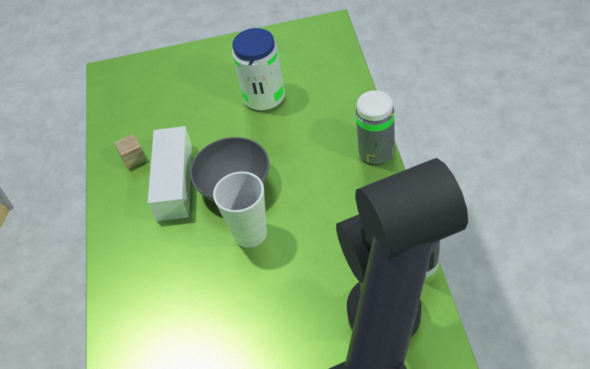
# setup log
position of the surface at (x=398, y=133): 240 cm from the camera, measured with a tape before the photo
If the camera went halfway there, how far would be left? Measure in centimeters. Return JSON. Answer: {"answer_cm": 120}
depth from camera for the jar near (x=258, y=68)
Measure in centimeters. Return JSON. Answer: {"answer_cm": 133}
